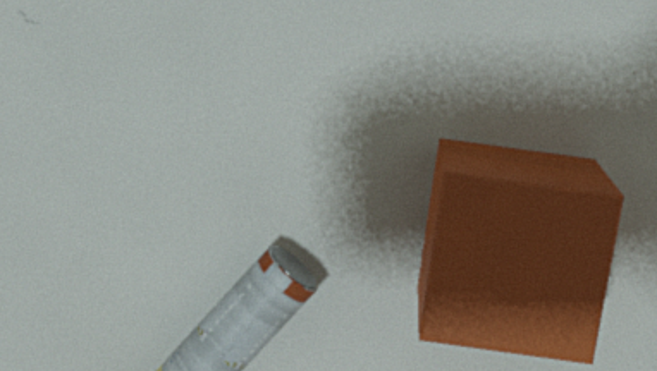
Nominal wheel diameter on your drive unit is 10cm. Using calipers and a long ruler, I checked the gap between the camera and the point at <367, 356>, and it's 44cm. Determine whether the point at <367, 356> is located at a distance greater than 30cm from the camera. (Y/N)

Y

